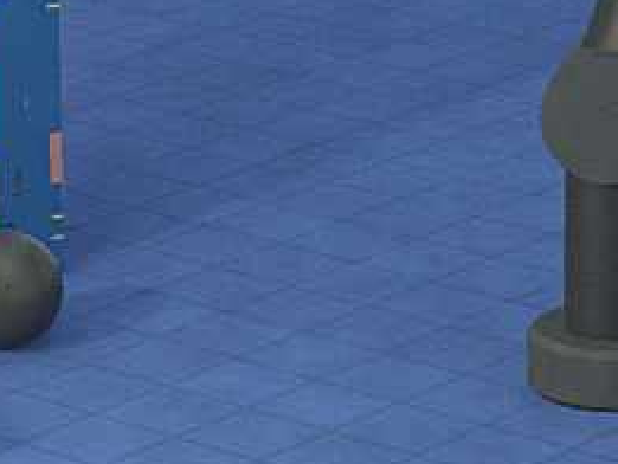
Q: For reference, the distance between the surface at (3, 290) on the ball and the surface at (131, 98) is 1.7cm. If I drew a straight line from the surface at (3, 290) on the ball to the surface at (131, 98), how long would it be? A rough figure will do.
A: Roughly 54cm. The 1.7cm figure must have the wrong number or unit.
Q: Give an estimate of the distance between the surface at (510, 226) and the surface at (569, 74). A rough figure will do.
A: Approximately 38cm.
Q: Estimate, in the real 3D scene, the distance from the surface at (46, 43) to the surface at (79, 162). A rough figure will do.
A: Approximately 27cm.
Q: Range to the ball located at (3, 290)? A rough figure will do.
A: Approximately 257cm.
